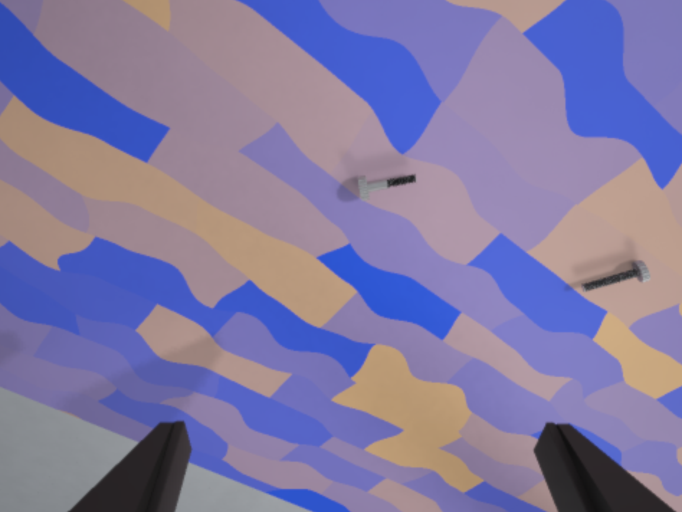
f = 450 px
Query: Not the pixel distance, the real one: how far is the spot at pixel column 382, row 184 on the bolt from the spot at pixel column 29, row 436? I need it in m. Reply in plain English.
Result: I'd say 1.948 metres.
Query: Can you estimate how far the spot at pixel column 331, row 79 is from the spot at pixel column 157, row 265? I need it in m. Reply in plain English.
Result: It's about 0.115 metres.
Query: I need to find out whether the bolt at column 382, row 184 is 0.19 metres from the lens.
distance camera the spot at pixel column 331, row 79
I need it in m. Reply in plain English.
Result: I'd estimate 0.161 metres.
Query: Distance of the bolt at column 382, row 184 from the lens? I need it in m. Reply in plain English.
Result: Roughly 0.176 metres.
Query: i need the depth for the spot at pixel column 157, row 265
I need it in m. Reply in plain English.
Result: Roughly 0.208 metres.
